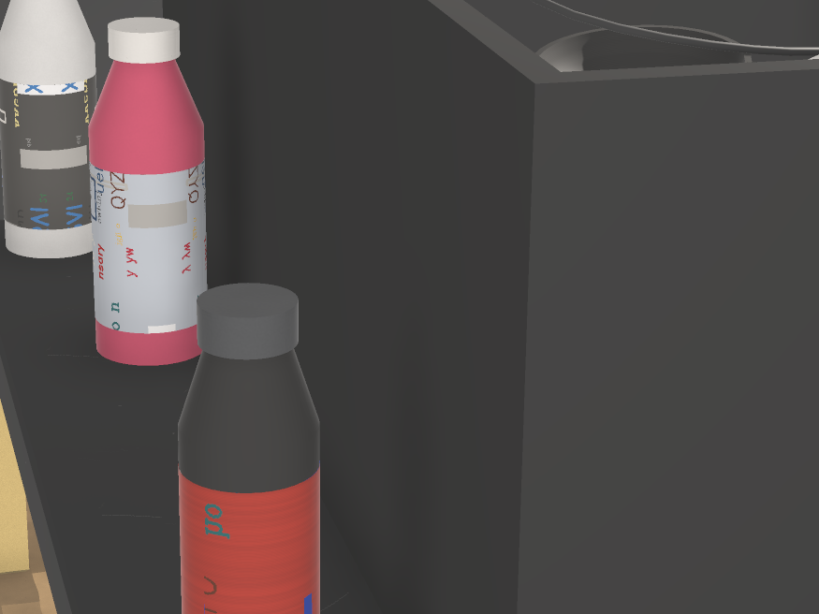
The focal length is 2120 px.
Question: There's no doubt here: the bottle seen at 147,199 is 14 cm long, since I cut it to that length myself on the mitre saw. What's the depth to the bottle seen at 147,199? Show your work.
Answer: Physical span = 14.0 cm (as stated)
Edge pixels: (142, 17), (153, 364)
Span in the image = sqrt((153 - 142)^2 + (364 - 17)^2) = 347 px
Distance = focal length * physical span / span in the image = 2120 * 14.0 / 347 = 85.5 cm
